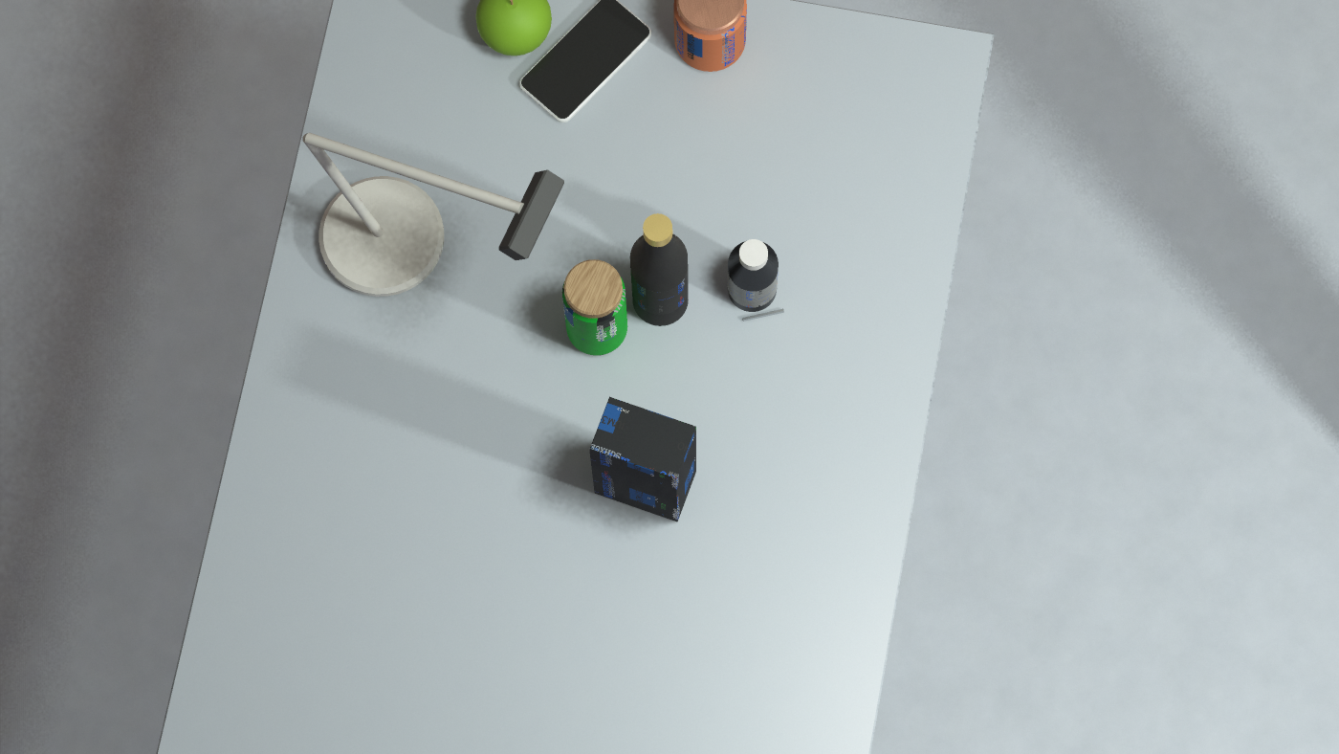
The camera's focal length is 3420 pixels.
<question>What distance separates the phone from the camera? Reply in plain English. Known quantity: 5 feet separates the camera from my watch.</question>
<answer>Approximately 12.3 feet.</answer>
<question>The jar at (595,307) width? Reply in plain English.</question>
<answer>Approximately 0.2 feet.</answer>
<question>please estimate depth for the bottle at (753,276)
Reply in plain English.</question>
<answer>11.7 feet, roughly.</answer>
